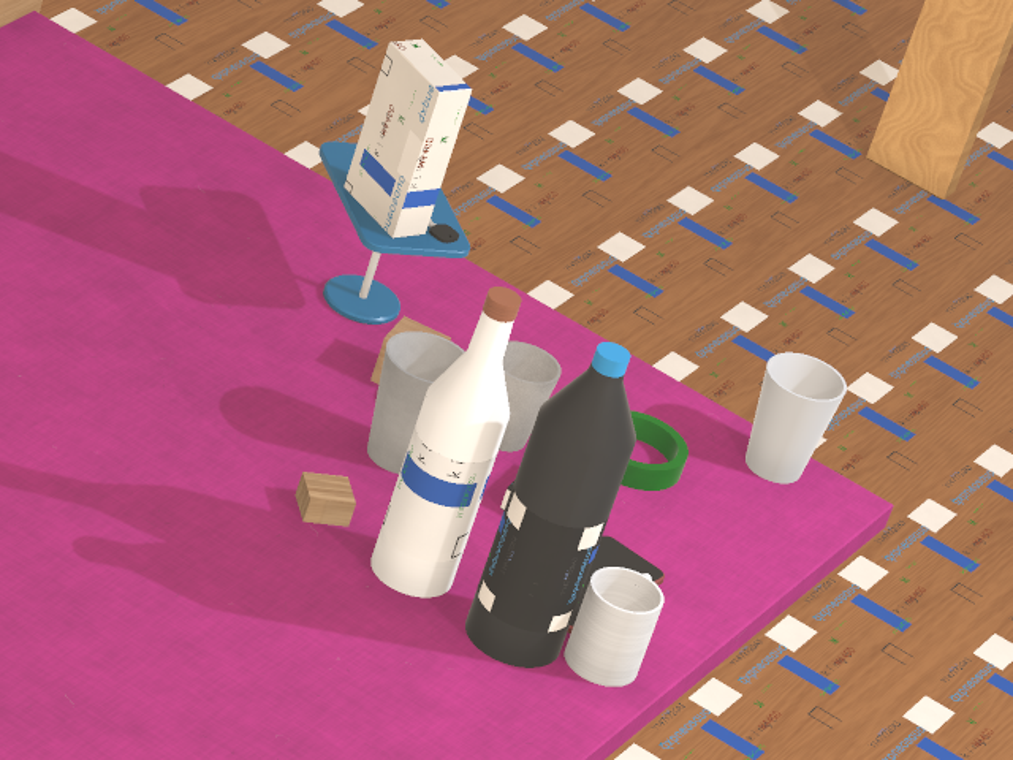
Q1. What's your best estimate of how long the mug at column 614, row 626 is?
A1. 10 centimeters

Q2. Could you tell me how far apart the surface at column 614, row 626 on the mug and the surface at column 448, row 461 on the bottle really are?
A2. 21 centimeters

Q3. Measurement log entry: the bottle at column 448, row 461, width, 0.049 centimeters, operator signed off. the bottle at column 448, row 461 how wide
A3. 0.049 centimeters can't be right. It looks like about 7 centimeters.

